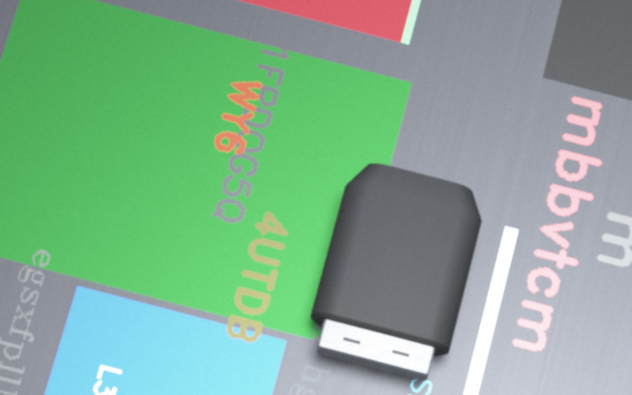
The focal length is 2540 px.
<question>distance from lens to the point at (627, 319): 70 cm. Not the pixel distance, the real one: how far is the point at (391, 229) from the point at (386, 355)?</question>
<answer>roughly 3.4 cm</answer>
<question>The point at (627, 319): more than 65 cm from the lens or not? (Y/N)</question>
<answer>Y</answer>
